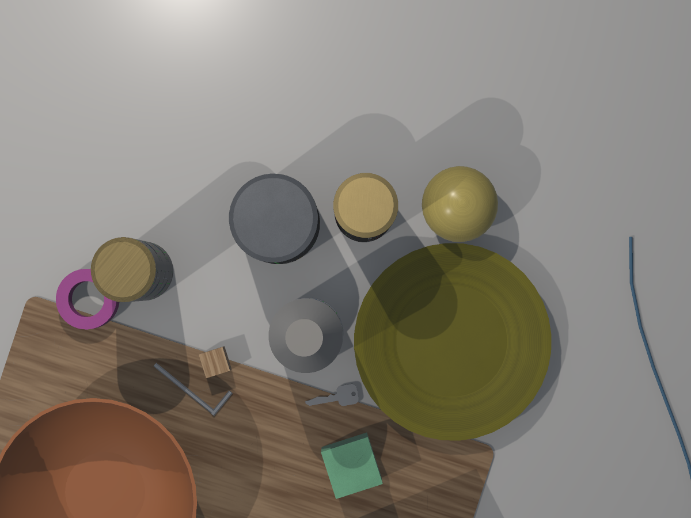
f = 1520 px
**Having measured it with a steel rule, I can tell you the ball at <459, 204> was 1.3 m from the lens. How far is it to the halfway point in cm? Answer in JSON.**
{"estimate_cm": 65}

